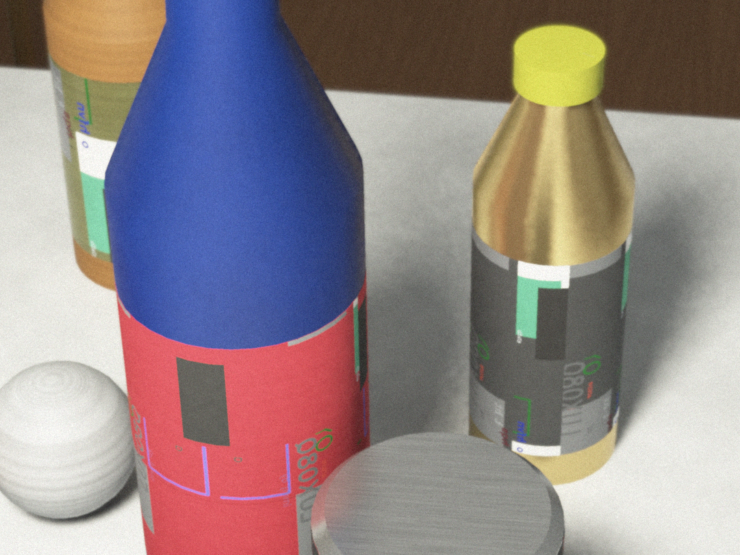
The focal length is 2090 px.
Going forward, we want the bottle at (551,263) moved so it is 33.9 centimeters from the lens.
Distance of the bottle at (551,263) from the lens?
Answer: about 71.2 centimeters
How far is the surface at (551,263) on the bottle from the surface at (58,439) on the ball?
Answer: about 18.2 centimeters
